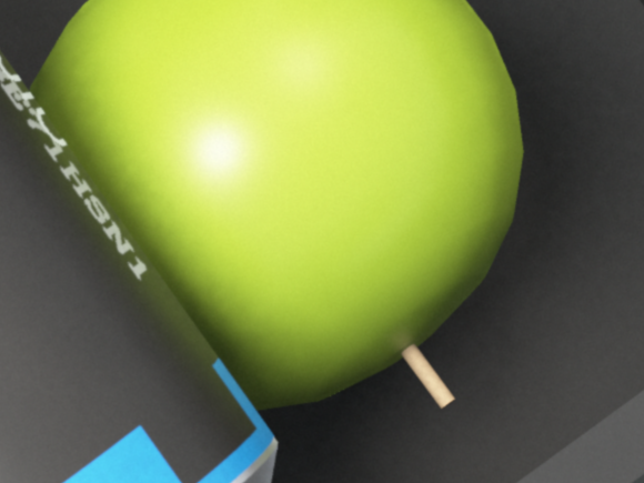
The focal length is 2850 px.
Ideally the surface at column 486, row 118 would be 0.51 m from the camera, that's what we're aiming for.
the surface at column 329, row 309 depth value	0.401 m
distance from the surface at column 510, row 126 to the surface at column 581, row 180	0.054 m
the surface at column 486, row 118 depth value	0.41 m
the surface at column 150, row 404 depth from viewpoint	0.361 m
